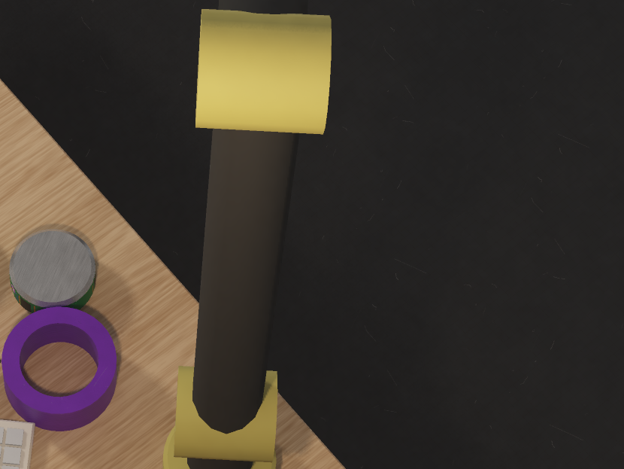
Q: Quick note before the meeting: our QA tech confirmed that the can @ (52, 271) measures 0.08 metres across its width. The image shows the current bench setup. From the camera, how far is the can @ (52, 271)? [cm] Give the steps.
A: Real size: about 8.0 cm (given)
Edge pixels: (10, 273), (94, 267)
Apparent size = sqrt((94 - 10)^2 + (273 - 267)^2) = 84 px
Focal length: about 2230 px
Depth = focal length * real size / apparent size = 2230 * 8.0 / 84 = 212.4 cm
